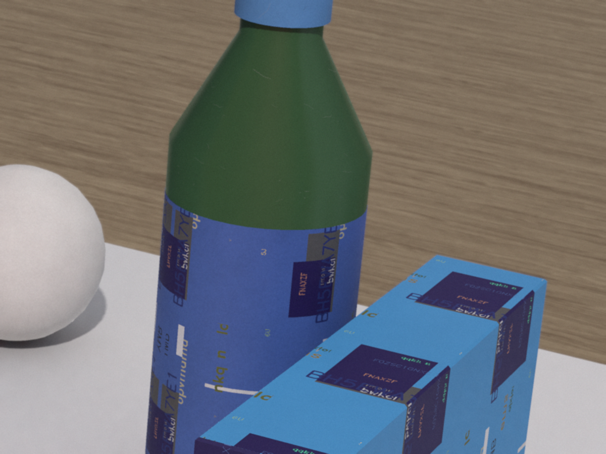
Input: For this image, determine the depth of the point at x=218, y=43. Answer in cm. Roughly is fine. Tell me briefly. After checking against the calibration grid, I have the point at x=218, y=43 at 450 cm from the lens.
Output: 450 cm.
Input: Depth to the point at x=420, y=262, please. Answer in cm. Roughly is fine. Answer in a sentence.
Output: The depth is 339 cm.
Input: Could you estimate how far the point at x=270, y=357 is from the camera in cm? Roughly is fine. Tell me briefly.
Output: 71 cm.
